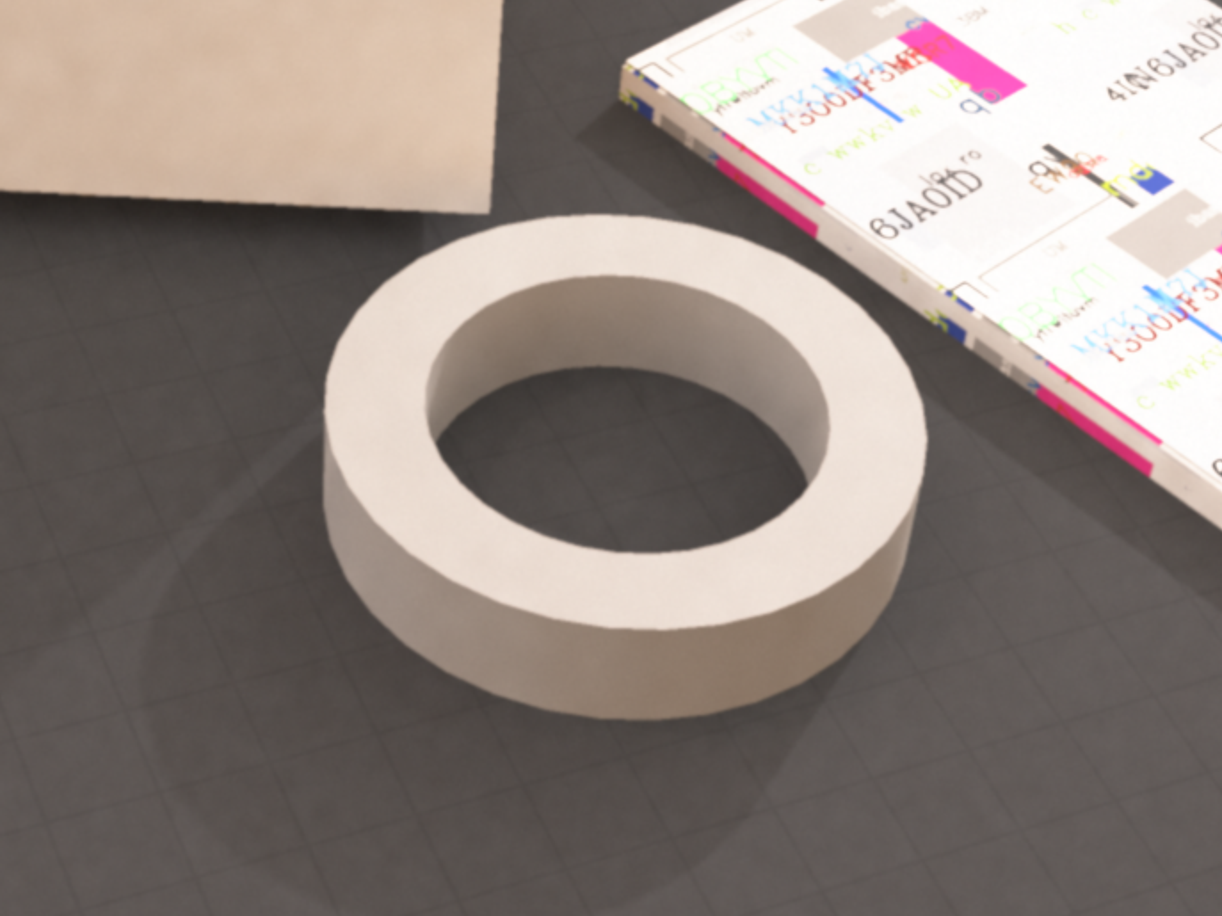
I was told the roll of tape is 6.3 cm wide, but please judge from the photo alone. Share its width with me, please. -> Roughly 10.9 cm.
